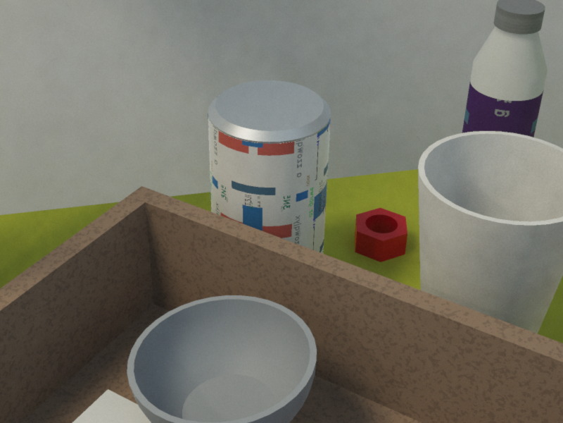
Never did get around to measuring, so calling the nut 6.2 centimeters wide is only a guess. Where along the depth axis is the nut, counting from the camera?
about 54.7 centimeters
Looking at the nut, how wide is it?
about 3.3 centimeters
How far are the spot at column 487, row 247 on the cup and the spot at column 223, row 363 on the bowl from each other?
about 14 centimeters
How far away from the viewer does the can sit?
about 44.5 centimeters
